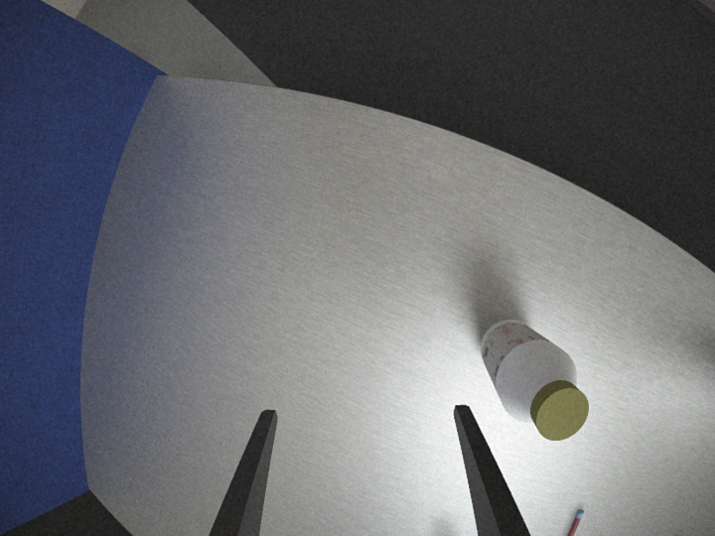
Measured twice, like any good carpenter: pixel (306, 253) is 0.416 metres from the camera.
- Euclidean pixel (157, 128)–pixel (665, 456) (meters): 1.055
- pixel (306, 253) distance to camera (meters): 0.416
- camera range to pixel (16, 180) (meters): 0.317
